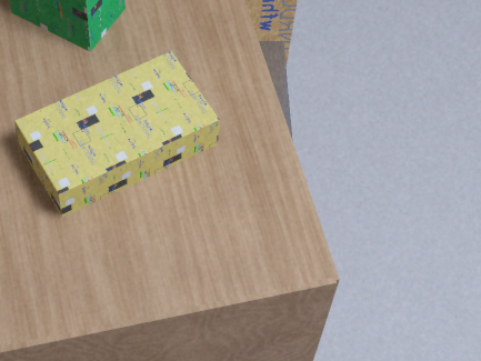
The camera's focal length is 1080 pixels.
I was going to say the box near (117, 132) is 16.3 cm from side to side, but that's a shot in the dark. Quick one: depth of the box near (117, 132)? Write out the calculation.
Actual span ≈ 9.7 cm
Opposite edges: (97, 84), (141, 178)
Apparent span = √((141 − 97)² + (178 − 84)²) = 104 px
Distance from the camera = focal length × actual span ÷ apparent span = 1080 × 9.7 ÷ 104 = 100.7 cm
